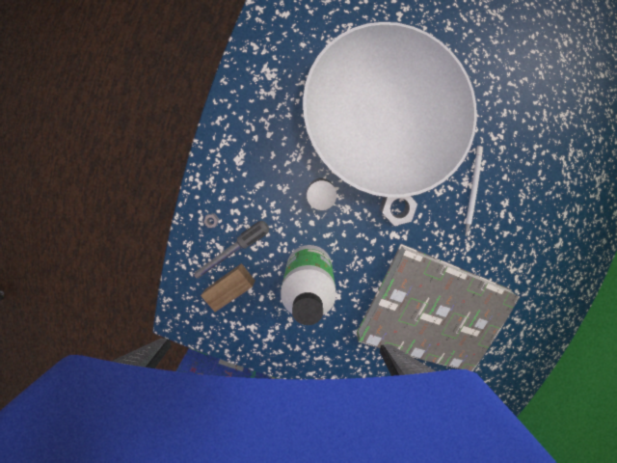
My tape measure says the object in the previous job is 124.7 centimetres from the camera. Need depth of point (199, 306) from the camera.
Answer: It's 43.4 centimetres away.
